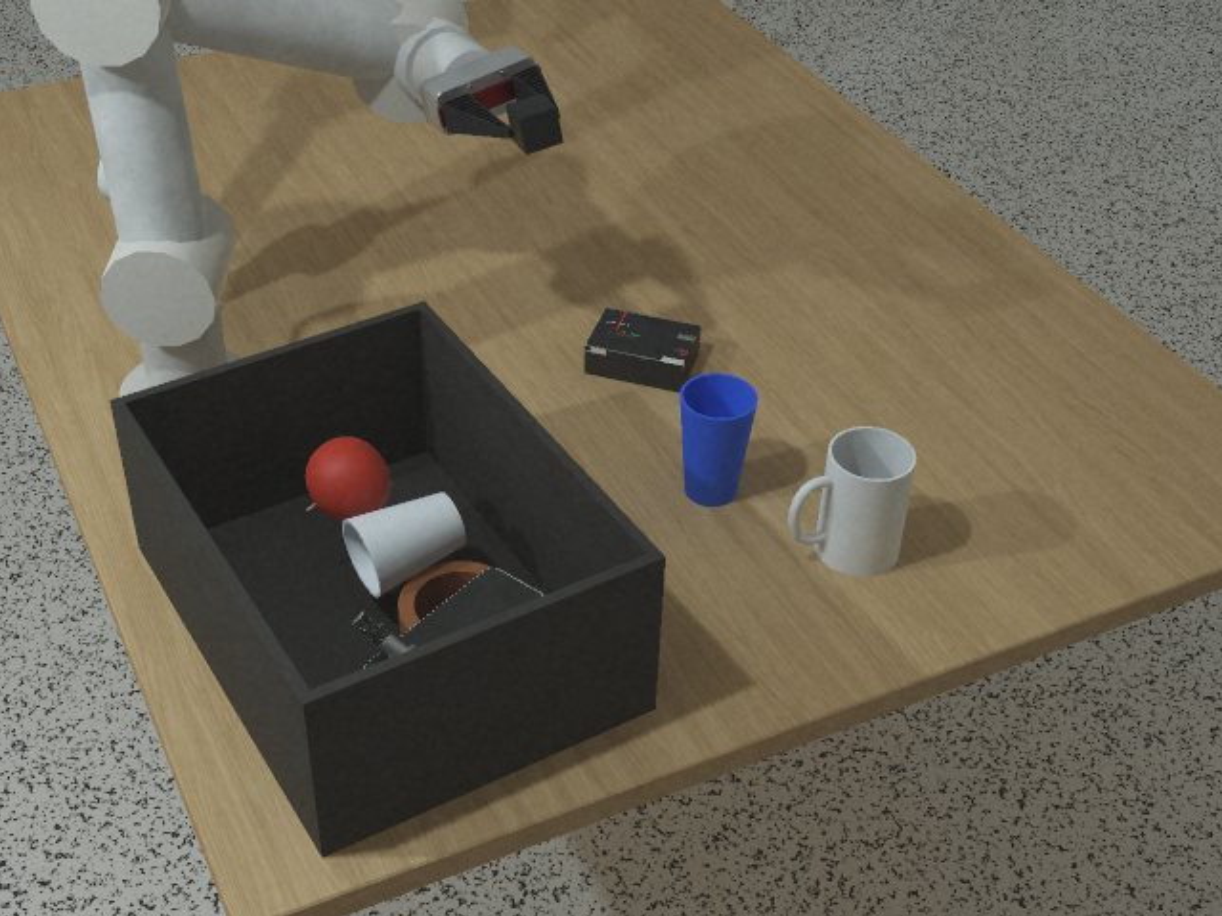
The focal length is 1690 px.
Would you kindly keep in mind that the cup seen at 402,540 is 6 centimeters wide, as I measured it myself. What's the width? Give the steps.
True size ≈ 6.0 cm (given)
So the width is 6.0 cm.
